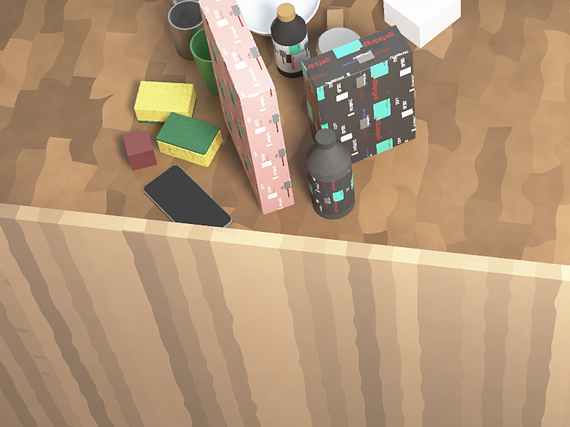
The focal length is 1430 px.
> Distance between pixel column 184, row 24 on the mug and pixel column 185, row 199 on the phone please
Approx. 0.35 meters.
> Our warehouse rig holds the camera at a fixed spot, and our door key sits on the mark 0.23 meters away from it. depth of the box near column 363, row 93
Approx. 2.17 meters.
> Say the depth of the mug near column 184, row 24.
Approx. 2.47 meters.
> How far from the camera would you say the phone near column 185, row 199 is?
Approx. 2.3 meters.
